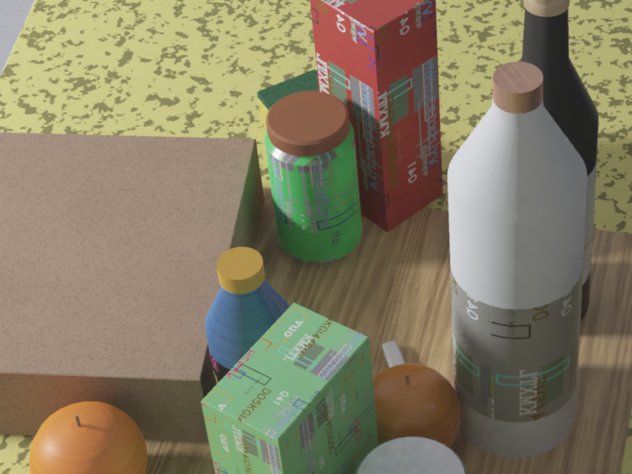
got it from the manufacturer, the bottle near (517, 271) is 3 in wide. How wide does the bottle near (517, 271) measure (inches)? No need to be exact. 3 in.
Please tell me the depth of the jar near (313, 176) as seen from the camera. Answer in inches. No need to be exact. 44 in.
